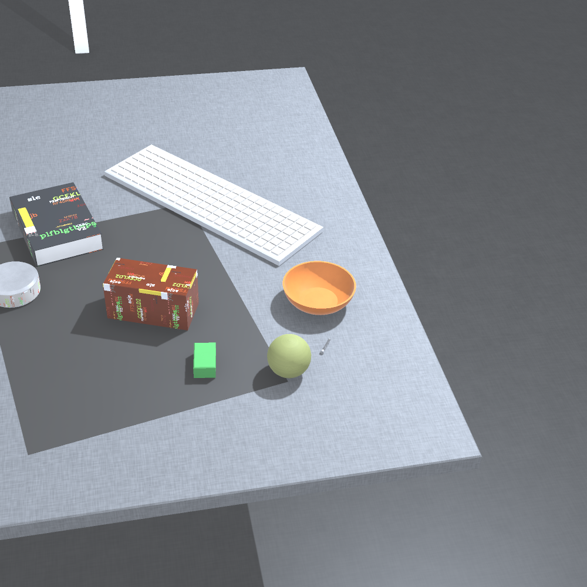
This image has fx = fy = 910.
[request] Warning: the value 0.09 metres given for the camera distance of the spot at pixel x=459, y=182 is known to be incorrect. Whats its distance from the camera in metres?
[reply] 3.06 metres
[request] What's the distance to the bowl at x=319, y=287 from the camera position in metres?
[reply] 1.54 metres
